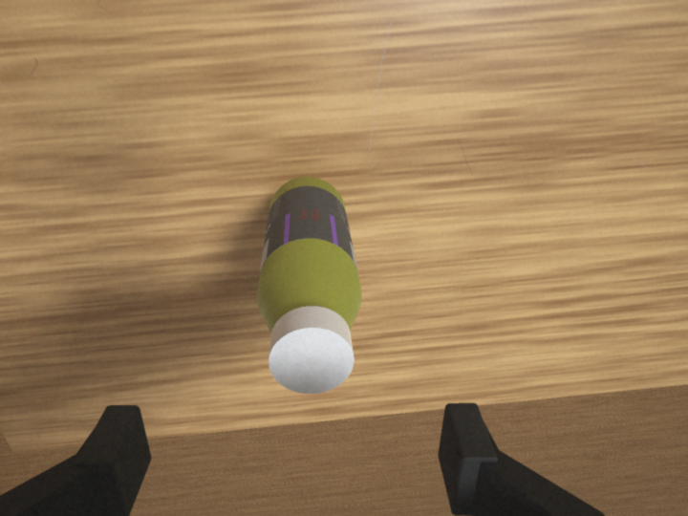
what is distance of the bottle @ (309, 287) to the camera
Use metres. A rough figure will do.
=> Approximately 0.19 m.
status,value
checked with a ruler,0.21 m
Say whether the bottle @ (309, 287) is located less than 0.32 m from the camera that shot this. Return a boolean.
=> True
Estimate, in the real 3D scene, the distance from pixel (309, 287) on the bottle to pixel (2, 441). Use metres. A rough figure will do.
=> Approximately 2.1 m.
